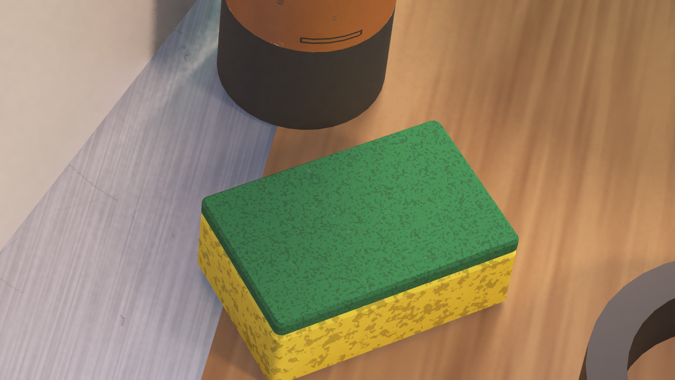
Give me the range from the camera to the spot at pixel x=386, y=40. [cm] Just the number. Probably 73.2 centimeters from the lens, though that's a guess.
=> 92.4
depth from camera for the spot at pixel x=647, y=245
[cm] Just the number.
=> 91.2
